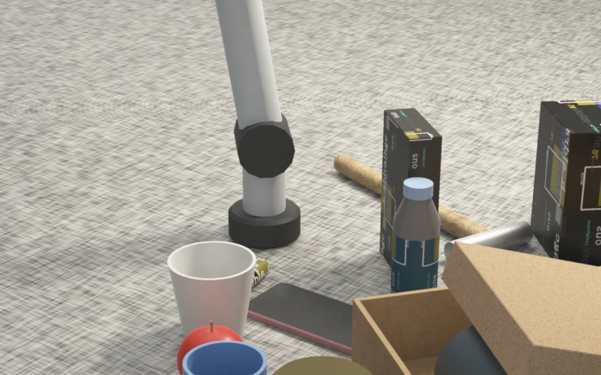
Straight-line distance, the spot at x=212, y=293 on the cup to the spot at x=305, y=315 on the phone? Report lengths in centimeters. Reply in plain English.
The vector from the spot at x=212, y=293 on the cup to the spot at x=305, y=315 on the phone has a length of 12.3 cm.

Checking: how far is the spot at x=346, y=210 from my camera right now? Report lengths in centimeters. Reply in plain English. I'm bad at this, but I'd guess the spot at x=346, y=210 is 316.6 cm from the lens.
In camera coordinates, the spot at x=346, y=210 has a depth of 149.7 cm.

